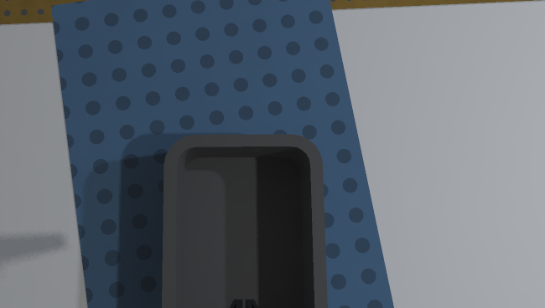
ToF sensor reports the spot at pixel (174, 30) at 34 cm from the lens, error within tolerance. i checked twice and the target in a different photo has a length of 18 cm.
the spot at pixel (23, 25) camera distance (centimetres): 33
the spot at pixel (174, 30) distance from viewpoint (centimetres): 34
